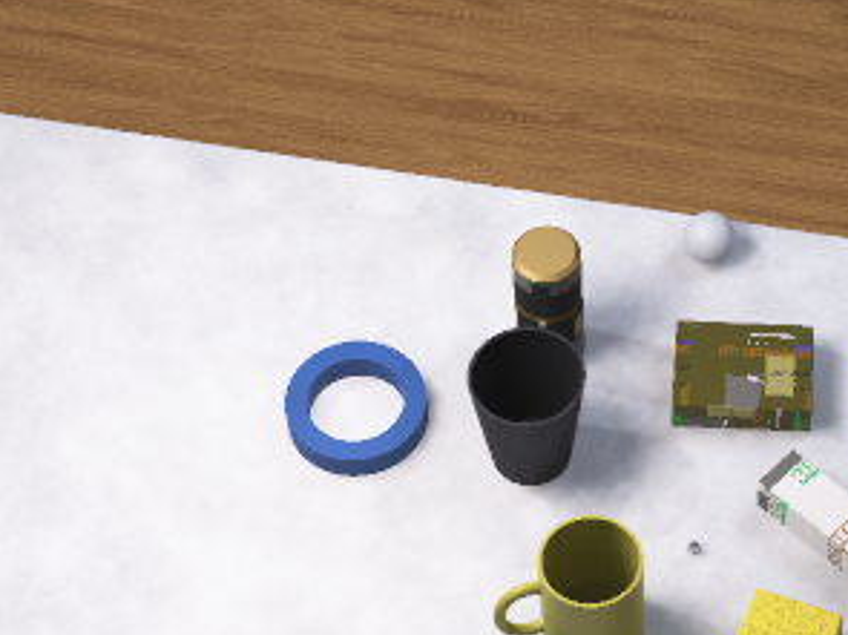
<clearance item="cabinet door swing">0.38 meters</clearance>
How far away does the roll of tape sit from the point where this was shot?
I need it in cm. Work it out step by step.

Physical span ~ 11.0 cm
Endpoints: (286, 409), (426, 409)
Span in pixels = 426 - 286 = 140 px
Focal length ~ 3210 px
Distance from the camera = focal length * physical span / span in pixels = 3210 * 11.0 / 140 = 252.2 cm
